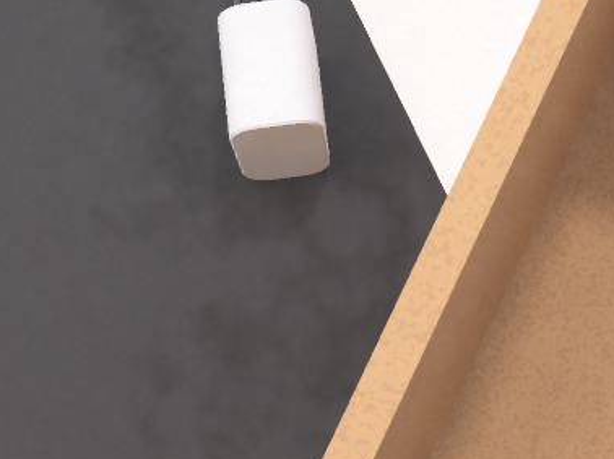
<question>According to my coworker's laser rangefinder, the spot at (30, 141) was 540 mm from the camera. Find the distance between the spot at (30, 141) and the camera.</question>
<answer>540 mm</answer>
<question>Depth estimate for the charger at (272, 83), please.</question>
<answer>About 484 mm</answer>
